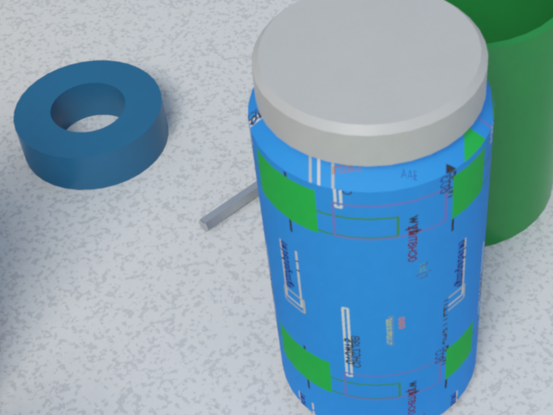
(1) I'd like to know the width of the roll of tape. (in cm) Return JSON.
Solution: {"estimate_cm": 6}
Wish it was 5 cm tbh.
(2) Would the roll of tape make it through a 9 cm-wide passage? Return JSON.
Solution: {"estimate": true}
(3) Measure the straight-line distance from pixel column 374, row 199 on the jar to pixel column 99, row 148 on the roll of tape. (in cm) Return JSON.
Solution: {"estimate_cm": 20}
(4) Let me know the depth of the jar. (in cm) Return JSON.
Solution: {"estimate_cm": 31}
